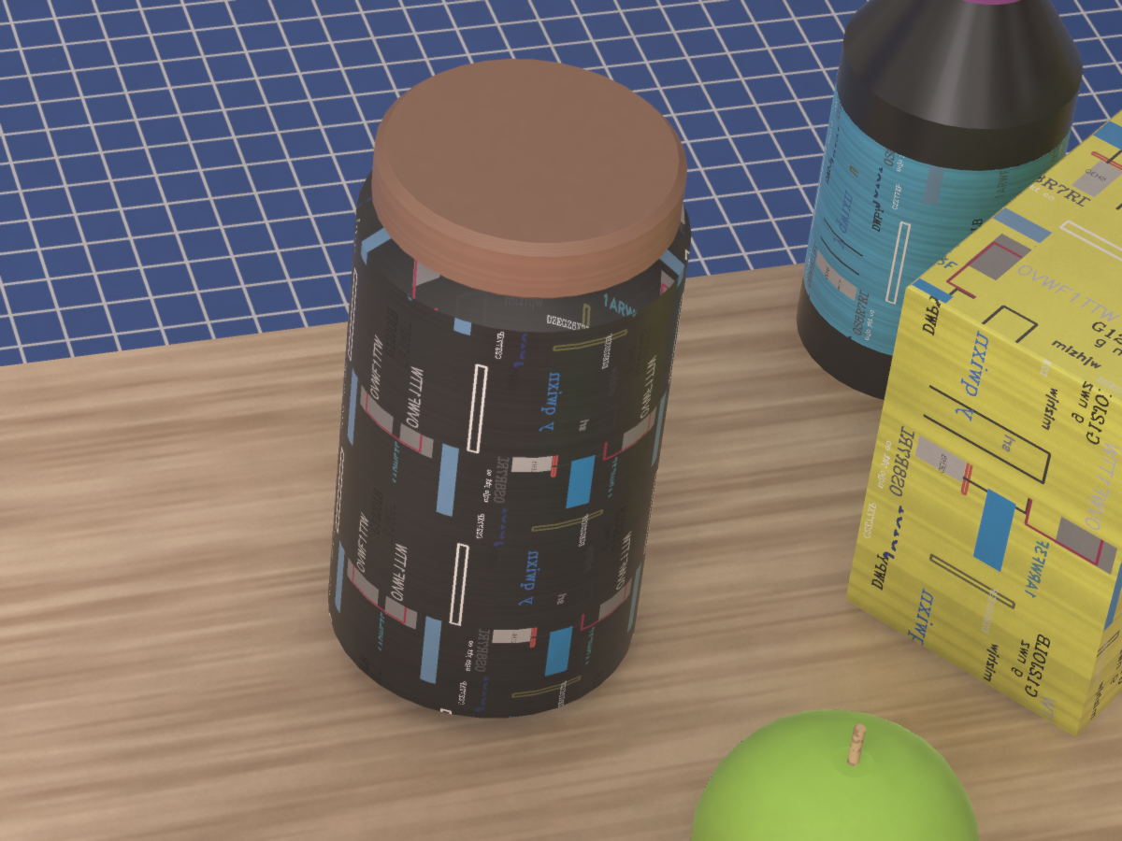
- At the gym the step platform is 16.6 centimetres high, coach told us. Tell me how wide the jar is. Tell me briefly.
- The true width of the jar is 7.1 centimetres.
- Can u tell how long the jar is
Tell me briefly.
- The longest visible dimension of the jar is 15.1 centimetres.
